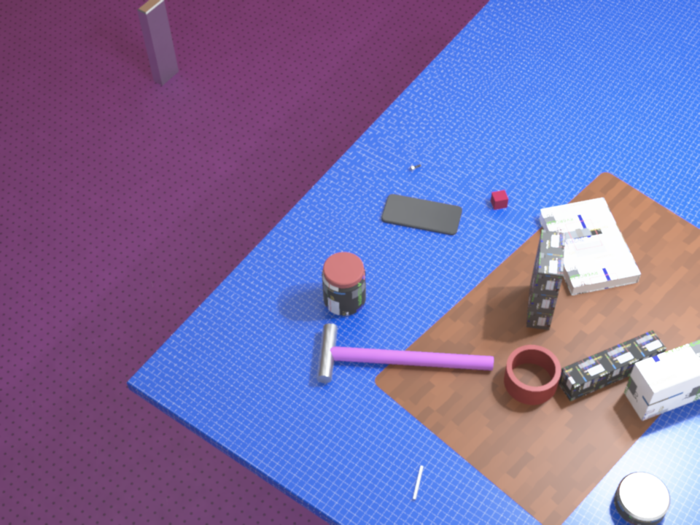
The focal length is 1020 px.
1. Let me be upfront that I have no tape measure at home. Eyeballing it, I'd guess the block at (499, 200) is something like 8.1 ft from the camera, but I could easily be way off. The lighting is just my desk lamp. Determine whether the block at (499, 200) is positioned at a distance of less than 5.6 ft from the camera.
No.
